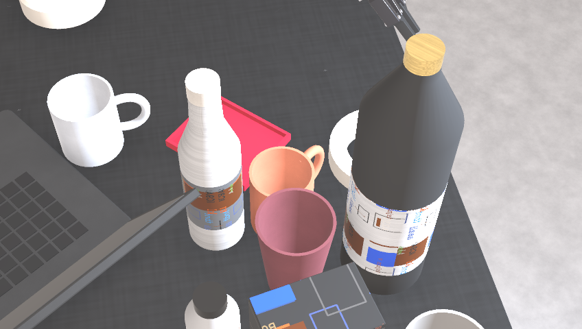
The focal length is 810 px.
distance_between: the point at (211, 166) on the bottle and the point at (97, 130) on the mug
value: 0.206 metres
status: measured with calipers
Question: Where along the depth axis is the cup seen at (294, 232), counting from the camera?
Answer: approx. 0.867 metres

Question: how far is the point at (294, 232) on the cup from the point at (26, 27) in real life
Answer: approx. 0.517 metres

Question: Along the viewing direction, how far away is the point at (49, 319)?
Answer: approx. 0.852 metres

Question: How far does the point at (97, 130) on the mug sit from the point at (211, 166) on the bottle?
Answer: 0.206 metres

